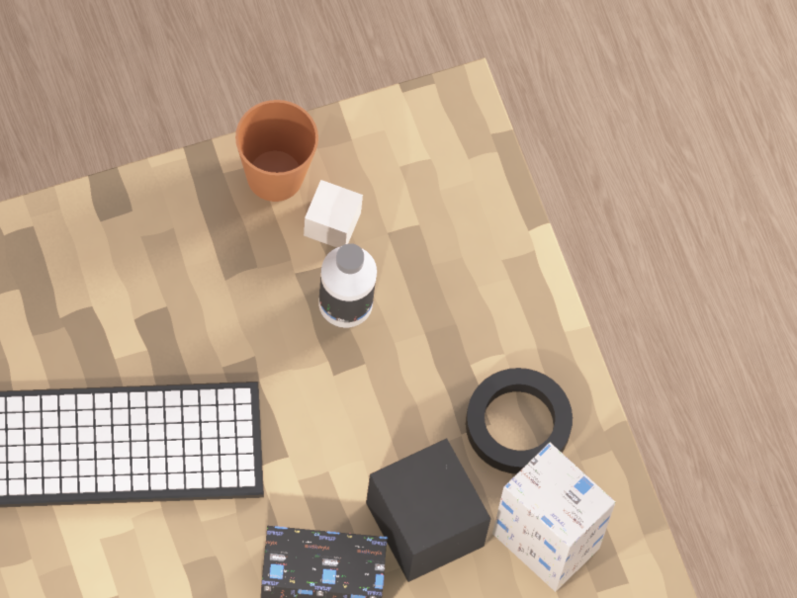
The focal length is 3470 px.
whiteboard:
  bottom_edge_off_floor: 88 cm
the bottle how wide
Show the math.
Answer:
Depth ≈ 371.4 cm
Edge pixels: (321, 282), (374, 288)
Span in the image = sqrt((374 - 321)^2 + (288 - 282)^2) = 53 px
Actual span = depth * span in the image / focal length = 371.4 * 53 / 3470 = 5.7 cm
